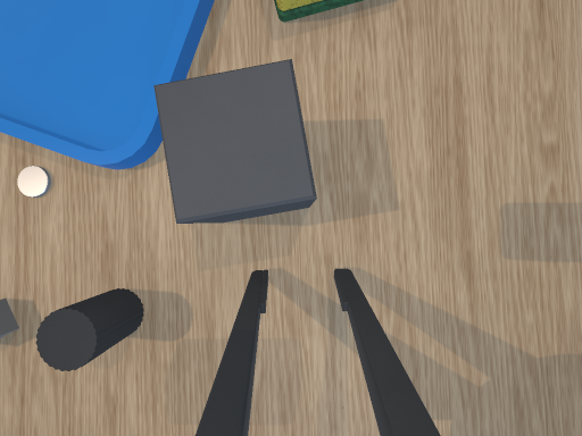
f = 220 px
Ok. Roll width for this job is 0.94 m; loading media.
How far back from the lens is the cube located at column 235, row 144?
Approx. 0.08 m
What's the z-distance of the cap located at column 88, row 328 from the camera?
Approx. 0.1 m
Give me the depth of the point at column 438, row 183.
Approx. 0.13 m
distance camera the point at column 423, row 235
Approx. 0.13 m
